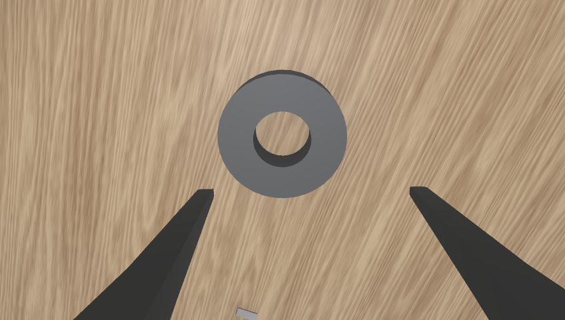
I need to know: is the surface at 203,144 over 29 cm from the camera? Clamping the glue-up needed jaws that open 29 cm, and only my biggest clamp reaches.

no

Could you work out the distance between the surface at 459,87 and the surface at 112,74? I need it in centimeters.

Straight line: 20 cm.

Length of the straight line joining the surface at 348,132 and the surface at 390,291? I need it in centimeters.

Looks like 12 cm.

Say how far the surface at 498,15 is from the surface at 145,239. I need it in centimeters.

Straight line: 25 cm.

